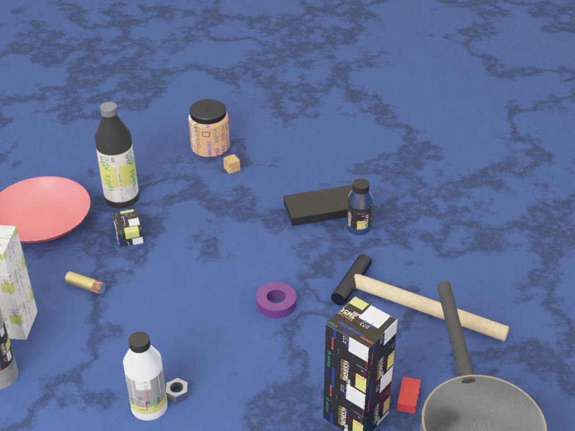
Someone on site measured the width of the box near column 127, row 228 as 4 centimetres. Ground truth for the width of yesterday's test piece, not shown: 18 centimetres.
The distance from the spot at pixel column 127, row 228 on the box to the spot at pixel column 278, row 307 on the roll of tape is 30 centimetres.
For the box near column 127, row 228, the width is 4 centimetres.
